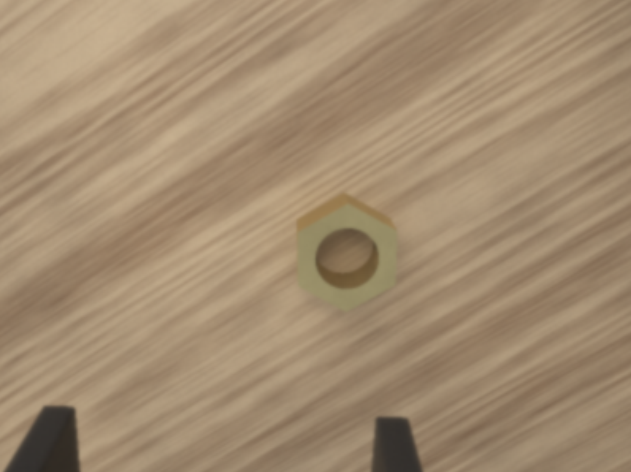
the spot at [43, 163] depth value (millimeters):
250
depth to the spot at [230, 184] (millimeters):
254
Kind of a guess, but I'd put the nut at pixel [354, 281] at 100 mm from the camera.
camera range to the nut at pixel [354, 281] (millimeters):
255
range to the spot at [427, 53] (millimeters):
246
